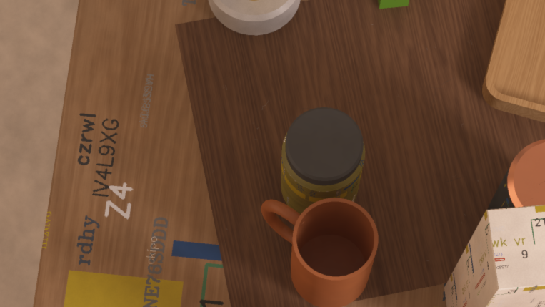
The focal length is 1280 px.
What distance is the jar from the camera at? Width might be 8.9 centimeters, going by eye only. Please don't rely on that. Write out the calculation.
Actual size ≈ 6.5 cm
Edge pixels: (281, 160), (363, 160)
Apparent size = 363 - 281 = 82 px
Depth = focal length × actual size / apparent size = 1280 × 6.5 / 82 = 101.5 cm
